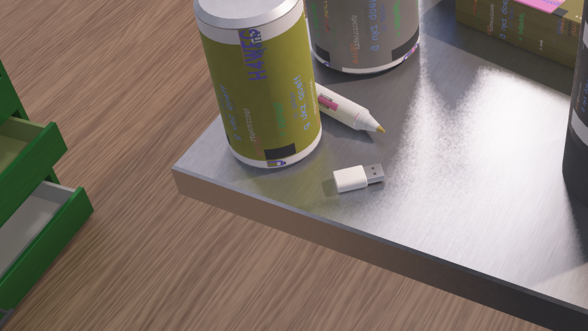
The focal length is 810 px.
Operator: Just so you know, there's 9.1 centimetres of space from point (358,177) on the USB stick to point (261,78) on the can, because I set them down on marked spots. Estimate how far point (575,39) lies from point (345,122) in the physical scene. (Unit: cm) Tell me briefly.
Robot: 17 centimetres
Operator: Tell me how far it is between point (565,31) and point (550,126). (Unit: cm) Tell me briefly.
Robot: Straight line: 7.4 centimetres.
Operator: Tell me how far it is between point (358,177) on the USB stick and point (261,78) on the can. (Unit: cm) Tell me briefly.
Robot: 9.1 centimetres
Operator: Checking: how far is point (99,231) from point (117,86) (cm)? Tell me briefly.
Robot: I get 50.2 centimetres.
